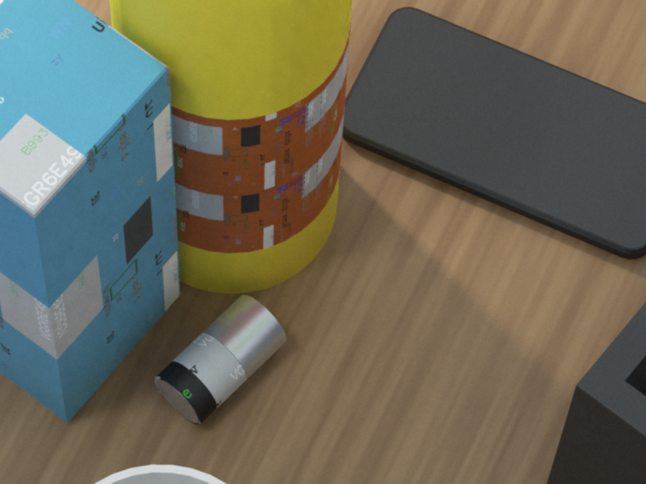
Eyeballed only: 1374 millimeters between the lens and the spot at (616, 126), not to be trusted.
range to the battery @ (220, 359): 1085 millimeters
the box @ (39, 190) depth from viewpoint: 925 millimeters
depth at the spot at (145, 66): 946 millimeters
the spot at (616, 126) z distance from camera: 1153 millimeters
